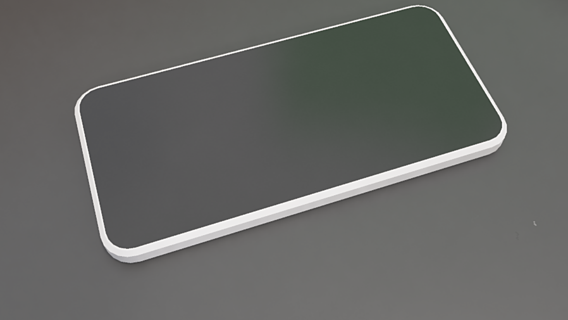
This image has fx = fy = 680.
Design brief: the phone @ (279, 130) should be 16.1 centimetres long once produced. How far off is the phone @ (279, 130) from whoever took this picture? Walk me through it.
True size ≈ 14.5 cm
Opposite edges: (89, 183), (471, 65)
Size in pixels = √((471 − 89)² + (183 − 65)²) = 400 px
Depth = focal length × true size ÷ size in pixels = 680 × 14.5 ÷ 400 = 24.6 cm
